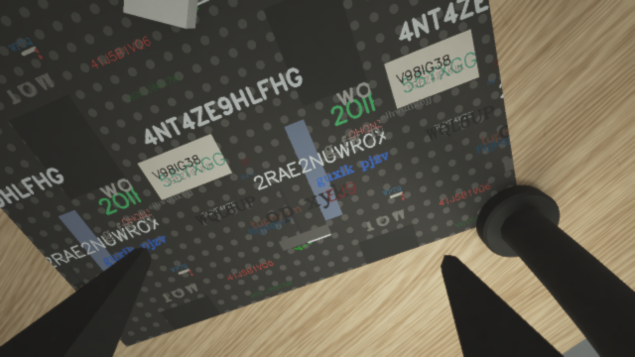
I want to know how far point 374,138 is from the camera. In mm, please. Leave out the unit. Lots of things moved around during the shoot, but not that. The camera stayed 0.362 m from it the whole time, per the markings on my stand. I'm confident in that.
362
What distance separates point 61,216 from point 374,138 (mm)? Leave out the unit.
358
